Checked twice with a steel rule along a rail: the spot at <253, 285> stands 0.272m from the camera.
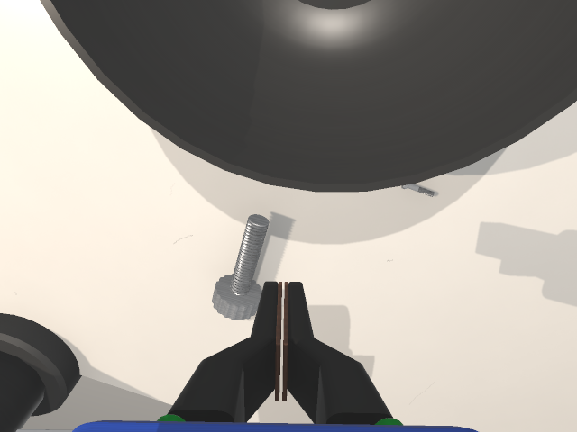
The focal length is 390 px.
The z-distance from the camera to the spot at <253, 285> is 0.272m.
